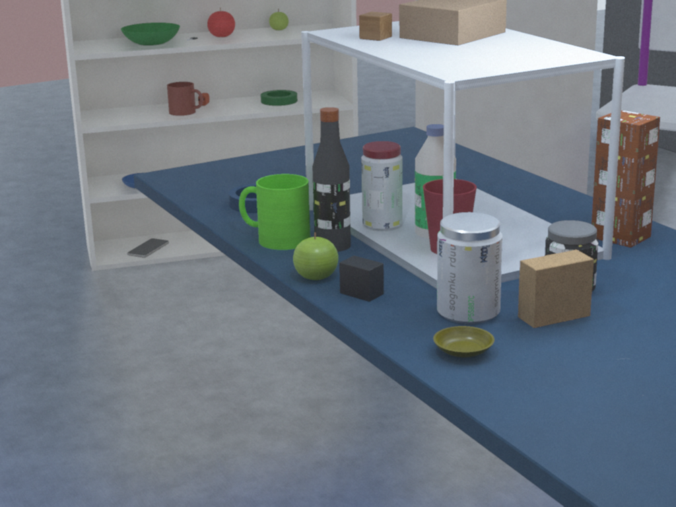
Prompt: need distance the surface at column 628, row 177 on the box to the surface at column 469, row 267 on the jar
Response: 0.41 m

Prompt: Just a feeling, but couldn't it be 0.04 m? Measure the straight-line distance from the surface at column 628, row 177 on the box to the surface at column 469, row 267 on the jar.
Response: 0.41 m

